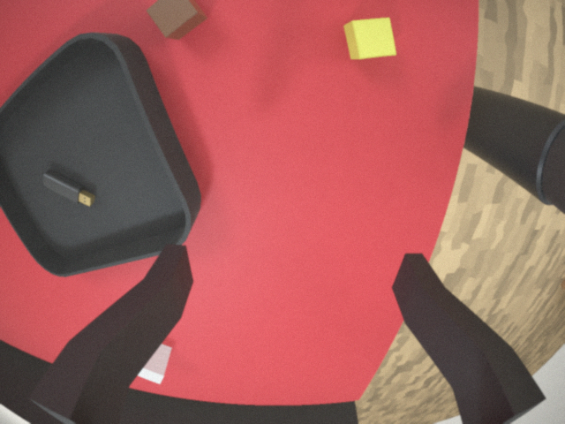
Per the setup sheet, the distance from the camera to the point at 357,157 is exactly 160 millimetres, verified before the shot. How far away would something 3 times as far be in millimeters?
That would be 480 millimetres.
